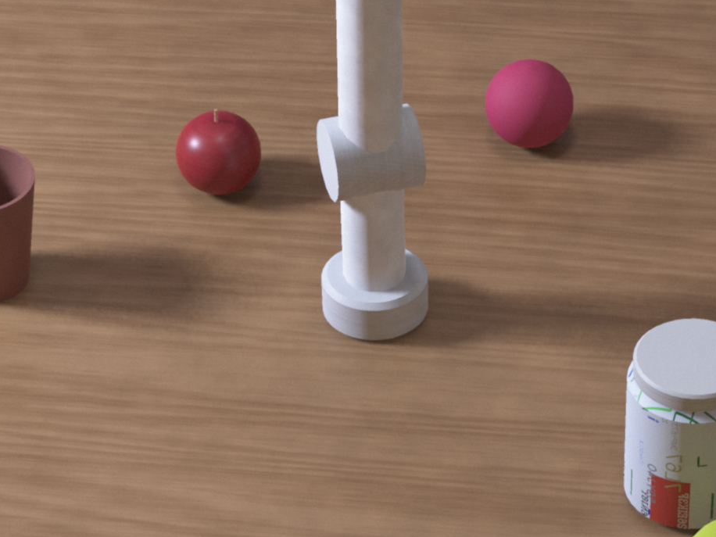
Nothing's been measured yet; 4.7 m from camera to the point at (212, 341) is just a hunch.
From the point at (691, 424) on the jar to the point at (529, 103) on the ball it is 0.4 m.
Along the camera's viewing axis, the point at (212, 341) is 2.5 m out.
